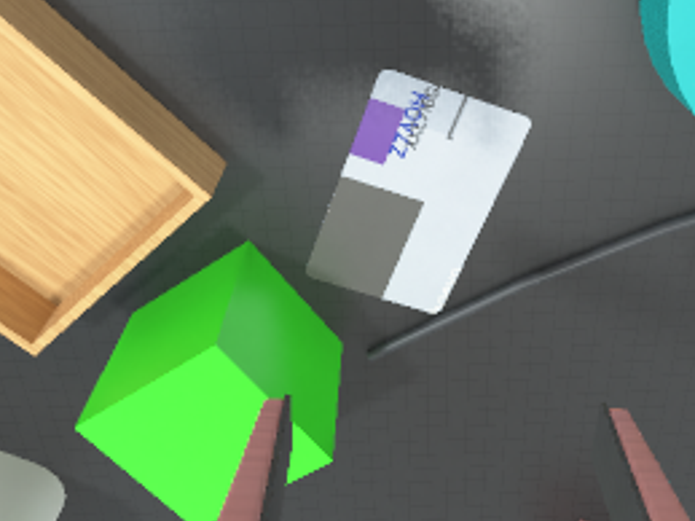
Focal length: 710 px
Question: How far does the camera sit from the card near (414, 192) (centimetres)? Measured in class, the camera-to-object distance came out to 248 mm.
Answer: 24.8

